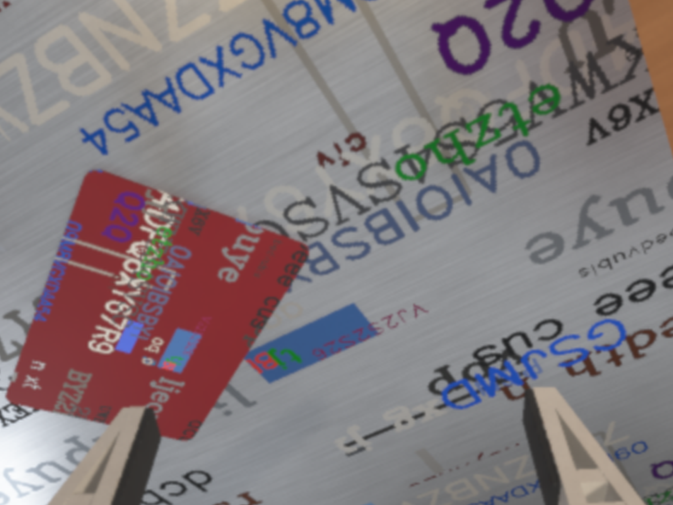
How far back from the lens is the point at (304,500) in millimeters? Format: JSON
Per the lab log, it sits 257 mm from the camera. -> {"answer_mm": 257}
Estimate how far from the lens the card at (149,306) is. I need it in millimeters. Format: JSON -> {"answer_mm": 191}
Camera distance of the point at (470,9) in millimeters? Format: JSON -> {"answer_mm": 147}
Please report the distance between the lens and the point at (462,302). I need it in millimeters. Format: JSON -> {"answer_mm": 199}
